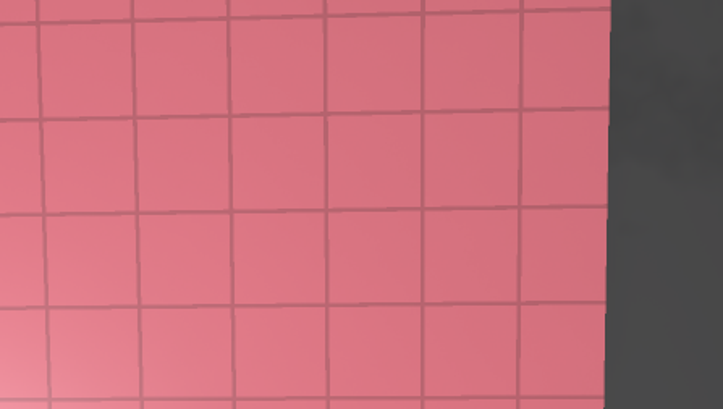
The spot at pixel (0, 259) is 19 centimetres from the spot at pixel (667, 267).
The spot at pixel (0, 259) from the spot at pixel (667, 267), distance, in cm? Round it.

19 centimetres.

